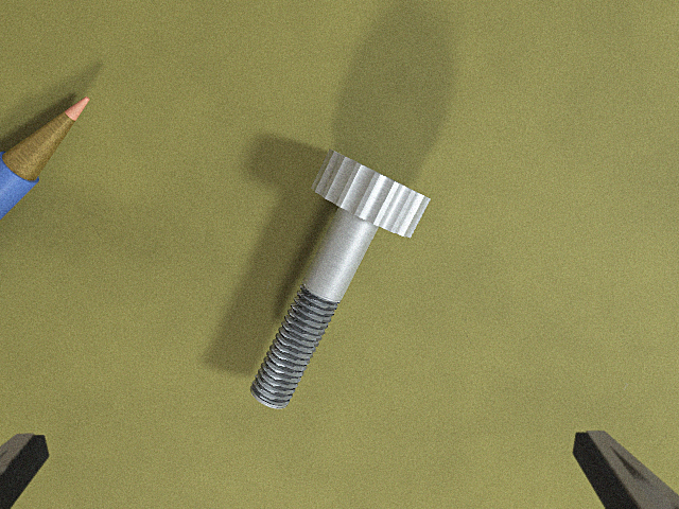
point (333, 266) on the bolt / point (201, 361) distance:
0.075 metres.
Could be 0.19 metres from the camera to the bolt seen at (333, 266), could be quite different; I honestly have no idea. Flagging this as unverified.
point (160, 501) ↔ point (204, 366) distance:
0.065 metres.
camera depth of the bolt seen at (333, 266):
0.182 metres.
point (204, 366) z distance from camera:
0.217 metres.
